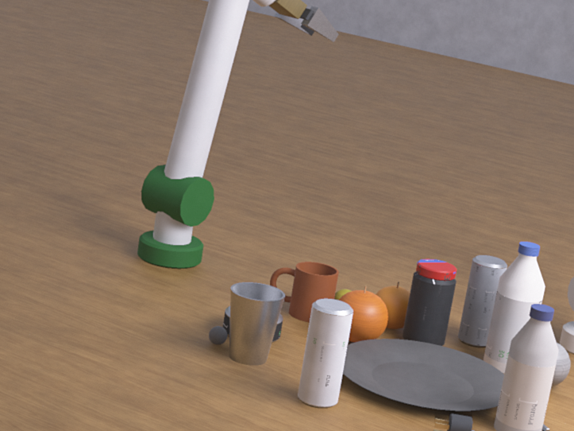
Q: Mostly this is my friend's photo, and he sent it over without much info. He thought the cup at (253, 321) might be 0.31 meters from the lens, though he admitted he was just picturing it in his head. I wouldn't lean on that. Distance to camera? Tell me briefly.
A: 1.85 meters or so.
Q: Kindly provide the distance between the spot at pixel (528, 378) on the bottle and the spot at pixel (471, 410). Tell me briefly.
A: Just about 0.12 meters.
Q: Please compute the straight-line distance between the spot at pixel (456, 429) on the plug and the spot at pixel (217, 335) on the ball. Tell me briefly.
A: I get 0.39 meters.
